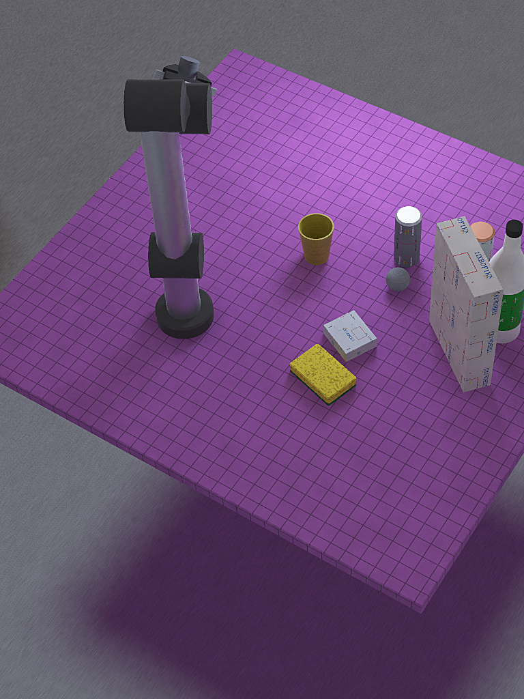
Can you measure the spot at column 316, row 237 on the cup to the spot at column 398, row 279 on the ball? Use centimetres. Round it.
21 centimetres
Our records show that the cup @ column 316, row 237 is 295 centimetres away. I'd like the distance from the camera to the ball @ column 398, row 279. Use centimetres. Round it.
285 centimetres
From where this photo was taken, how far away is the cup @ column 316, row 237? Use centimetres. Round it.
295 centimetres
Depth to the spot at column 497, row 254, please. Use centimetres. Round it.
265 centimetres
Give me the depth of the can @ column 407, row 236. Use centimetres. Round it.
284 centimetres
